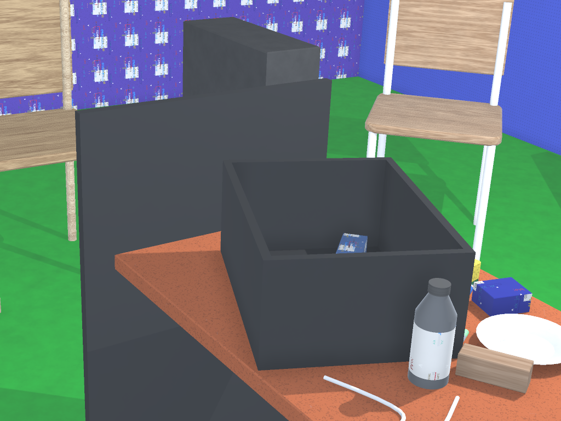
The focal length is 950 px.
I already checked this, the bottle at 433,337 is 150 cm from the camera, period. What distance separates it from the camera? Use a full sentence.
Relative to the camera, the bottle at 433,337 sits at a depth of 150 cm.
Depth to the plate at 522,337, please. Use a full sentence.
In camera coordinates, the plate at 522,337 has a depth of 170 cm.
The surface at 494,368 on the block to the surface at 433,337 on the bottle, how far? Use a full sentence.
In the real scene, the surface at 494,368 on the block and the surface at 433,337 on the bottle are separated by 13 cm, point to point.
